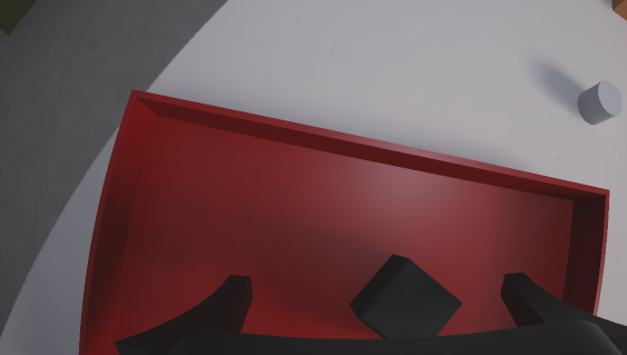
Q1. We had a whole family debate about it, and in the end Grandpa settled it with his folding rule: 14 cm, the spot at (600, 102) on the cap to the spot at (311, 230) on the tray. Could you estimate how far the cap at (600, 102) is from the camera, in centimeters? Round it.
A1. 13 cm

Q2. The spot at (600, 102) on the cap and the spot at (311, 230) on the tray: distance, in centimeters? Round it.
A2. 14 cm

